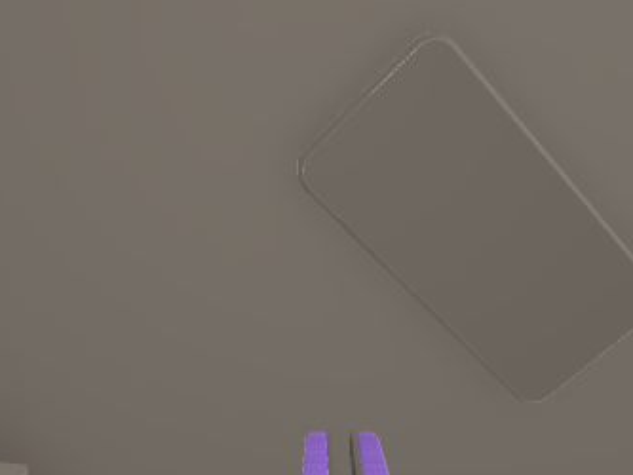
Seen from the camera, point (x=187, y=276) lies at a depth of 22.5 cm.
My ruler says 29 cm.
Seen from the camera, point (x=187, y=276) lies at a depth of 29 cm.
